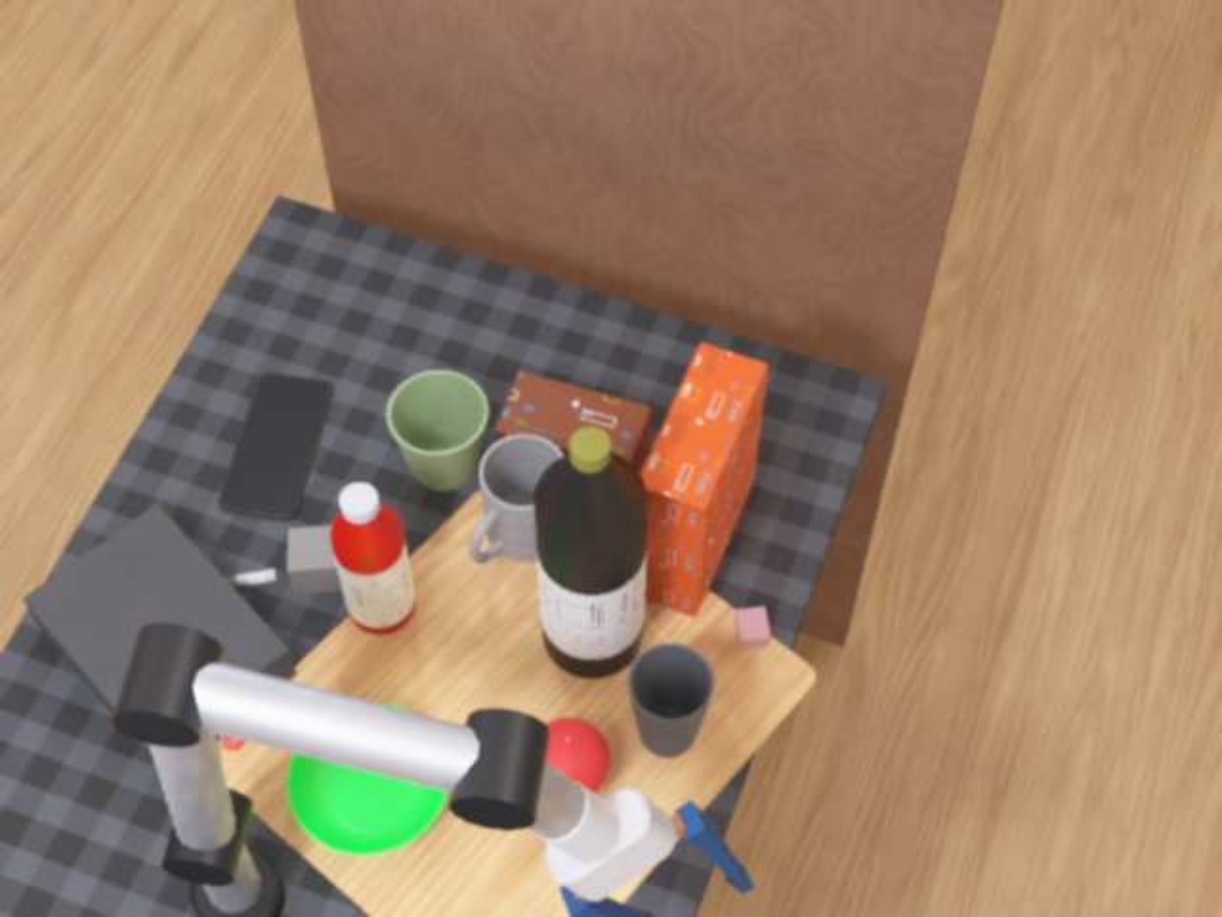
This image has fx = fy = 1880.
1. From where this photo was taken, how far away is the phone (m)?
1.73 m.
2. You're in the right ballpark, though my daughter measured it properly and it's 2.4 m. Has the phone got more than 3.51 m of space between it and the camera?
Nope.
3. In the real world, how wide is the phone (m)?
0.1 m.
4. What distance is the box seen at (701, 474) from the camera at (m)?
2.08 m.
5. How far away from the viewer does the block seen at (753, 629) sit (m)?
2.25 m.
